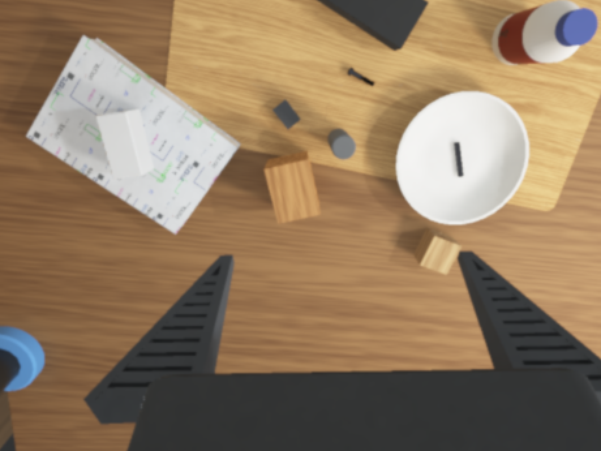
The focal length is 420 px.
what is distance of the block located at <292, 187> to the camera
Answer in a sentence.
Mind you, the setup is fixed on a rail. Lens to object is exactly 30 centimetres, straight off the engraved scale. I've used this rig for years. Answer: That's given as 30 centimetres.
